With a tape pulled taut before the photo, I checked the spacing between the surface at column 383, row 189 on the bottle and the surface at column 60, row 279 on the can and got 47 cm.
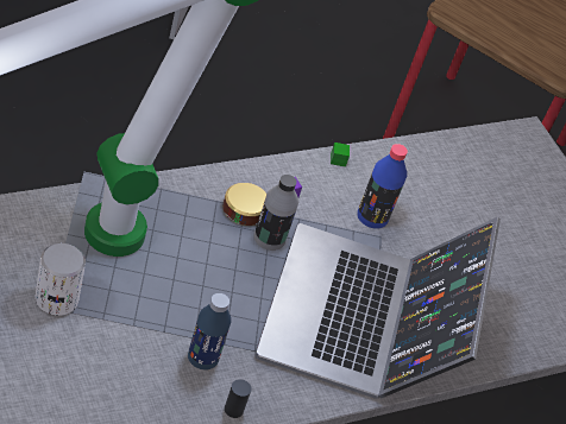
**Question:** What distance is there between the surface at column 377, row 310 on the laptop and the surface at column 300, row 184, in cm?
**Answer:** 22 cm

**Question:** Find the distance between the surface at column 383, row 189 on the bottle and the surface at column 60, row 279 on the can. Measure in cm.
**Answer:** The answer is 47 cm.

